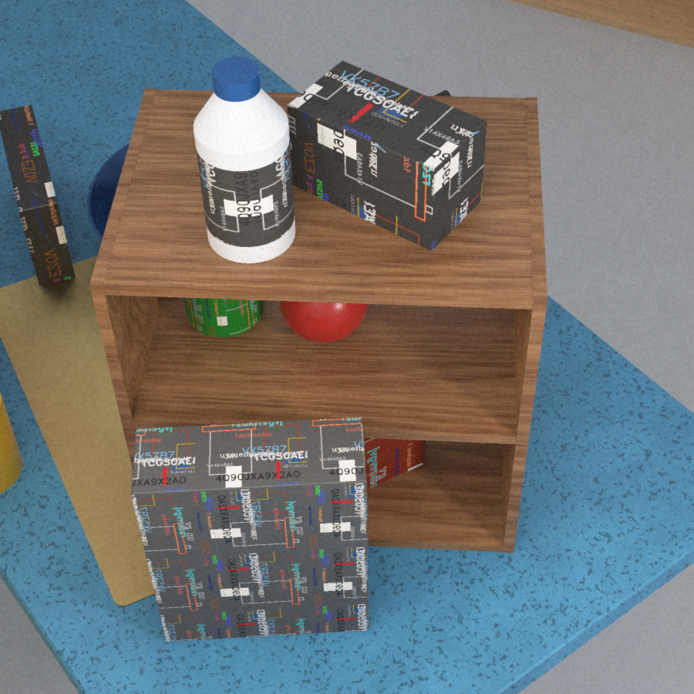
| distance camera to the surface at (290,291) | 34.3 in. |
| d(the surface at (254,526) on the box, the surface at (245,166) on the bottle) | 10.2 in. |
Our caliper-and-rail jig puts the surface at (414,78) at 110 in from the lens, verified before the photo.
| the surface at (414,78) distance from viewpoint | 110 in. |
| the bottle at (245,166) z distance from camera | 35.9 in. |
